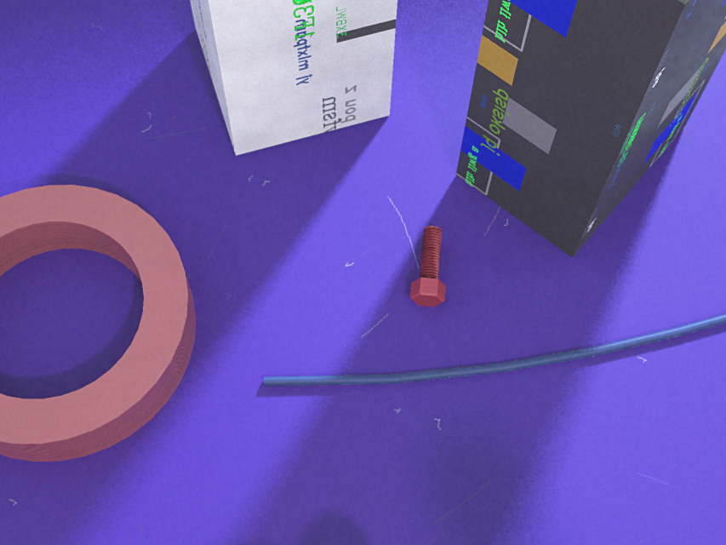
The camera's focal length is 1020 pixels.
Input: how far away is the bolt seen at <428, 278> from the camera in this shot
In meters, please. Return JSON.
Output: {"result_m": 0.419}
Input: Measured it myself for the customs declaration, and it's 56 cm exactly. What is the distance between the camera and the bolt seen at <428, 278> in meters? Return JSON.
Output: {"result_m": 0.56}
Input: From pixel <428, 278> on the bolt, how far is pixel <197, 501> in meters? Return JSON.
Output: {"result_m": 0.17}
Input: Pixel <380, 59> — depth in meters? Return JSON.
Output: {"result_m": 0.572}
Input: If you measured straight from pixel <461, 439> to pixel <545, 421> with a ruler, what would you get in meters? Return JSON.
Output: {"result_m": 0.046}
